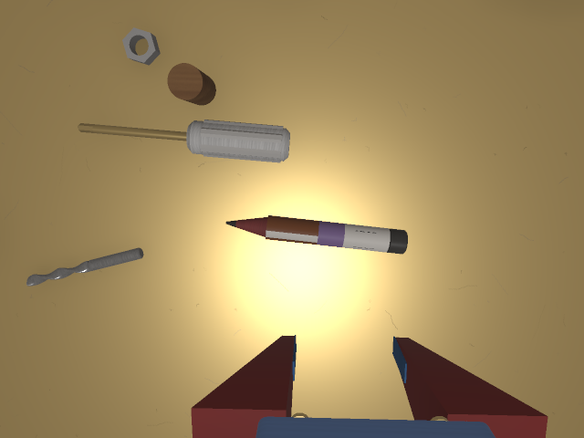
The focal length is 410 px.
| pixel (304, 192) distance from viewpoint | 294 mm |
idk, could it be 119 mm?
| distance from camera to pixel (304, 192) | 294 mm |
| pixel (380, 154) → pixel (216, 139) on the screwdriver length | 114 mm |
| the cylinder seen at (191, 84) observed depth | 241 mm |
